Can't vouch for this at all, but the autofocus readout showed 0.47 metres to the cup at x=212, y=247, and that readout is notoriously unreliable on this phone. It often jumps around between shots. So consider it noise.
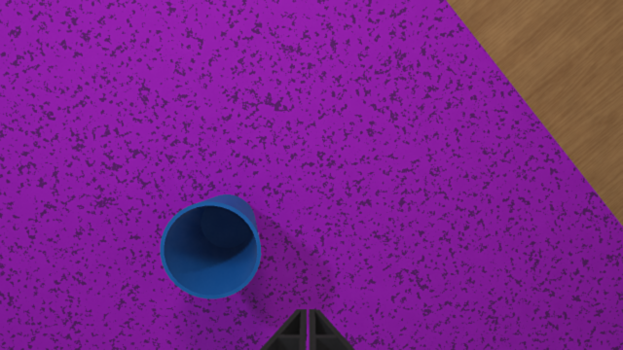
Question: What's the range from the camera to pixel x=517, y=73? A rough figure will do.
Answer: Approximately 1.19 metres

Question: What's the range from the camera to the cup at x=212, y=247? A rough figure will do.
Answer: Approximately 0.46 metres

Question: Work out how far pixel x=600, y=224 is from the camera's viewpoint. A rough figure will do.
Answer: Approximately 0.48 metres

